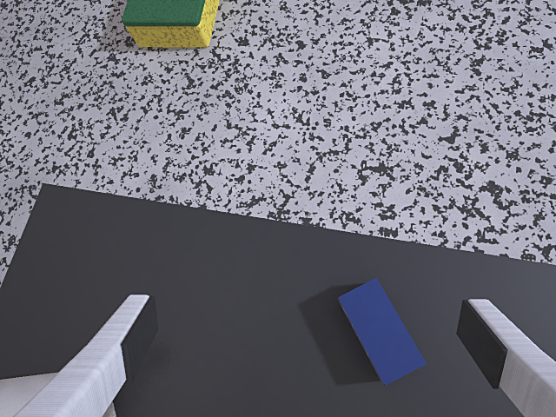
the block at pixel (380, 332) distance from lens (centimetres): 21
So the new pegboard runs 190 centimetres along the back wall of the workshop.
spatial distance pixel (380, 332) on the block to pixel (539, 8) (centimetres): 27
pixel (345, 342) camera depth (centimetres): 23
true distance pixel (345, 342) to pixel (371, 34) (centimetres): 23
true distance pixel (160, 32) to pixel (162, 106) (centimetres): 6
